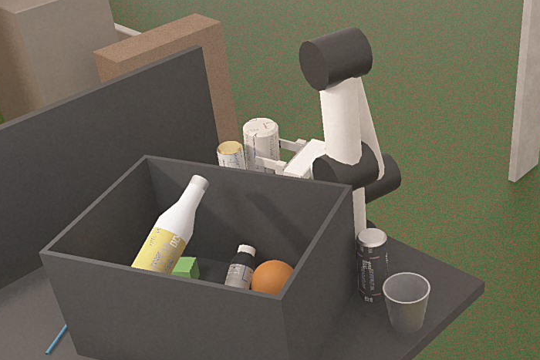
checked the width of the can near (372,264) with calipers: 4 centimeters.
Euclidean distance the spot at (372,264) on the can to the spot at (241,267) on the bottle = 18 centimeters
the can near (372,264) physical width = 4 centimeters
